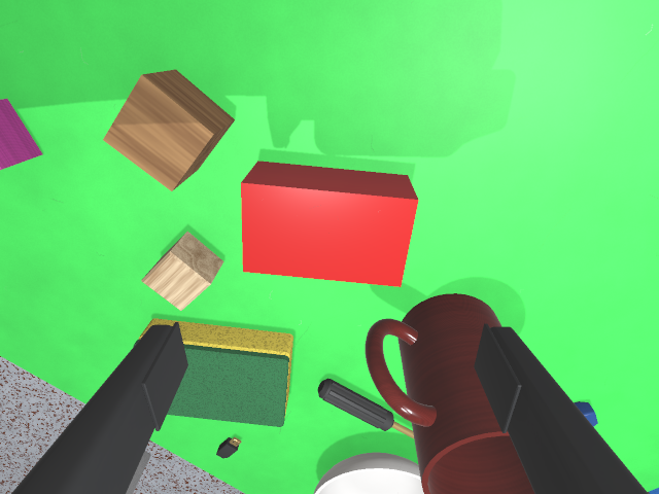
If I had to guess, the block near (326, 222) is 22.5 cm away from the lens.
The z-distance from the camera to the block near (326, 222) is 19.8 cm.
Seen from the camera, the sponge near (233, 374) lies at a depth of 26.6 cm.
